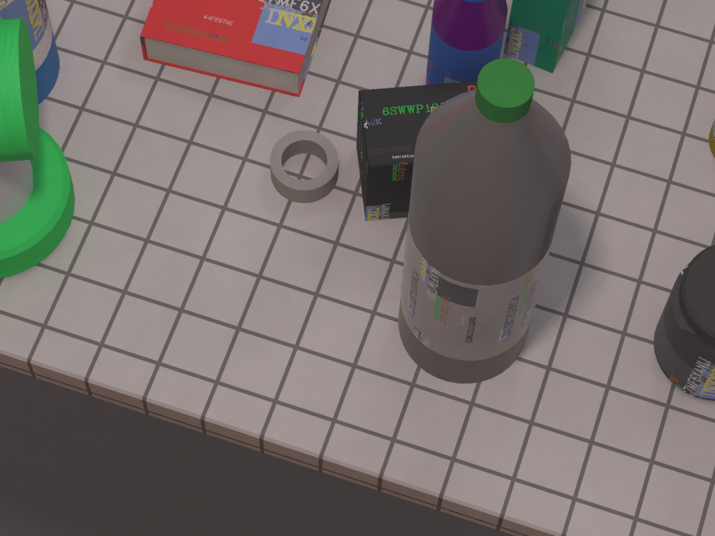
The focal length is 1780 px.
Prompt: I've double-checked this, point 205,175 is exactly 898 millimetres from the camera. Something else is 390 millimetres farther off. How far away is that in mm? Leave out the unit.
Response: 1288

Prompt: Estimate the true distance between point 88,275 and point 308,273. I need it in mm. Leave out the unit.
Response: 107

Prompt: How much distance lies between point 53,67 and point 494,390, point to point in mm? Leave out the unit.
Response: 278

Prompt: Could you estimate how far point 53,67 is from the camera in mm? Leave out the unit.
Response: 909

